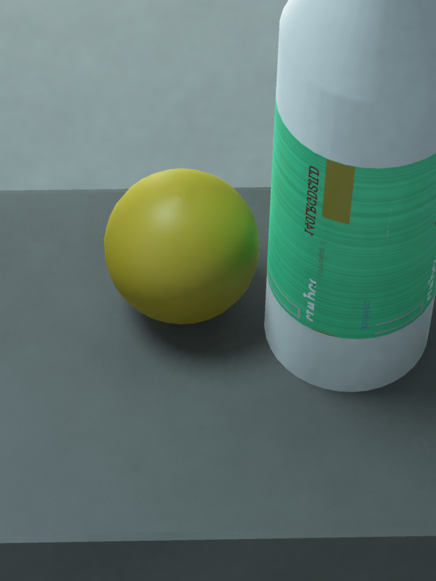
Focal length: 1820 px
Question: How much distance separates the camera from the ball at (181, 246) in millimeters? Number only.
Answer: 787

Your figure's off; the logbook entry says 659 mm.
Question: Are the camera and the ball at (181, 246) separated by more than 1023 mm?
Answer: no

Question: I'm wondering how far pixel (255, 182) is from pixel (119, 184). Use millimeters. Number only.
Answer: 111

